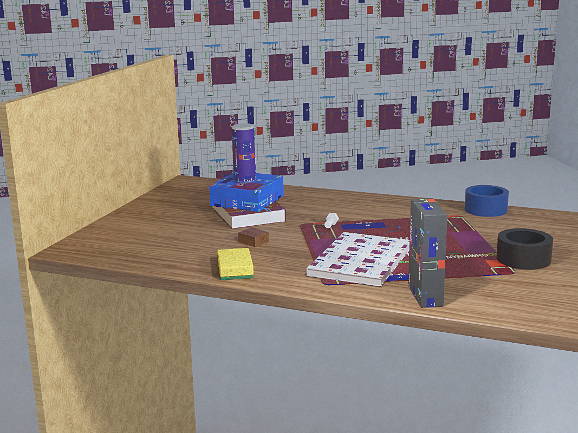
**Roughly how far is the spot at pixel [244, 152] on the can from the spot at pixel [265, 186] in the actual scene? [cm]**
9cm

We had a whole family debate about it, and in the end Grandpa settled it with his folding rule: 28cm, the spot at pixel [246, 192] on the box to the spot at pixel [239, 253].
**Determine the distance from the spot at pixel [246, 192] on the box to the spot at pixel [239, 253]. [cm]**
28cm

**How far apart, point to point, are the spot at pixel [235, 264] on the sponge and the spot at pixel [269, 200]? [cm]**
38cm

